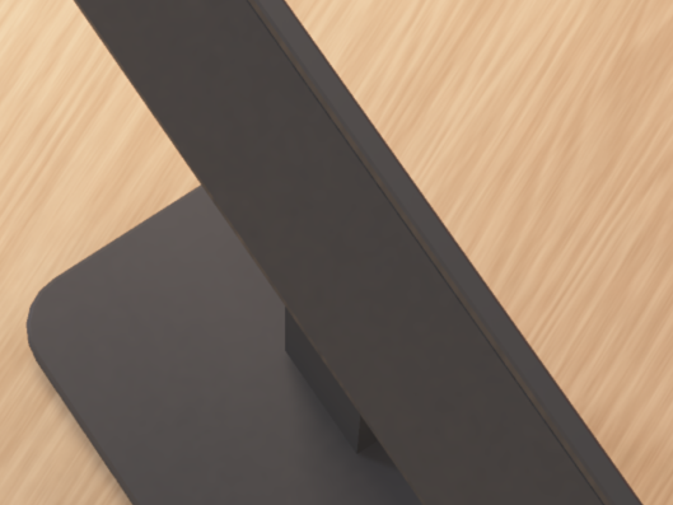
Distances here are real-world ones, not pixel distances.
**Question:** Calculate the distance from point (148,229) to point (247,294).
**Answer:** About 5.2 cm.

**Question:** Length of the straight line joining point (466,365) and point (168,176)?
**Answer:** About 45 cm.

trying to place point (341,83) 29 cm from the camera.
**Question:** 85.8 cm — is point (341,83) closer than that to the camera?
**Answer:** No.

